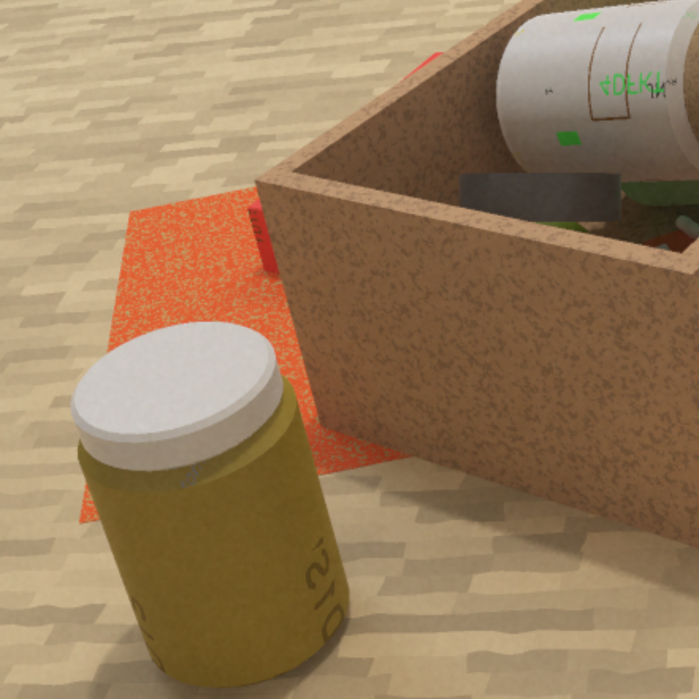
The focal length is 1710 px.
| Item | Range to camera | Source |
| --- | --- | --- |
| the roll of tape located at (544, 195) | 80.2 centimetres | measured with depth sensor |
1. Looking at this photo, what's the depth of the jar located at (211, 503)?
It's 67.4 centimetres away.
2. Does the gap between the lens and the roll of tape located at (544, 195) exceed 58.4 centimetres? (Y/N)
Y.
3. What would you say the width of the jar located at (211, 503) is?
8.9 centimetres
